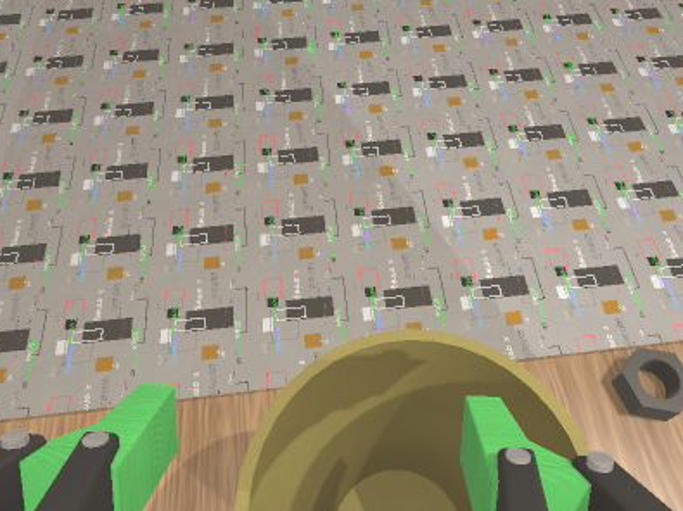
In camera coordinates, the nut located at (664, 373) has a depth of 24.3 centimeters.
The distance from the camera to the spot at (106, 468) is 10.3 centimeters.
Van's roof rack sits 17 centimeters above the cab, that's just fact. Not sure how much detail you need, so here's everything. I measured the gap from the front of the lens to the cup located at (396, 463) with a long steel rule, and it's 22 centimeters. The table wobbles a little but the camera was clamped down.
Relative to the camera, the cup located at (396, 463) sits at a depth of 22 centimeters.
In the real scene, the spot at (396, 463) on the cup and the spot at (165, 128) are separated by 117.4 centimeters, point to point.
